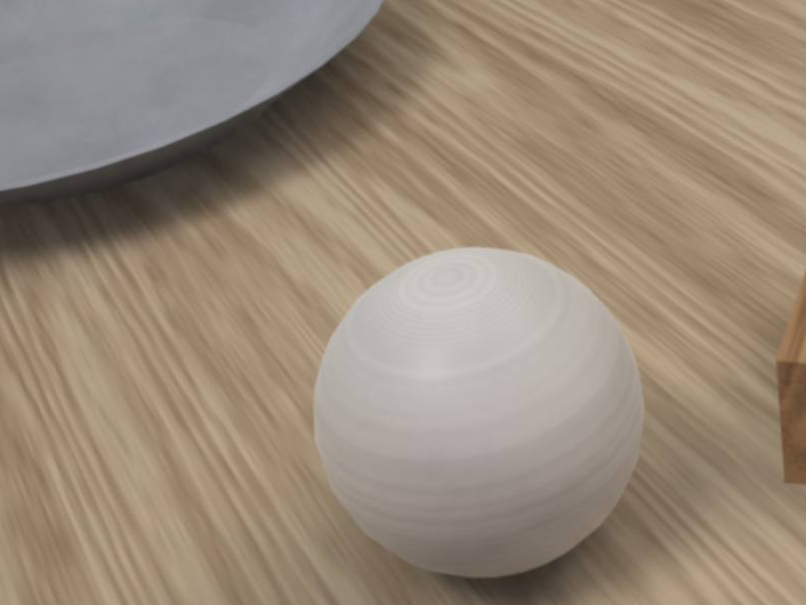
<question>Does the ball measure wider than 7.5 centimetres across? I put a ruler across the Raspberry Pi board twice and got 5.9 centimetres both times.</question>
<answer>no</answer>
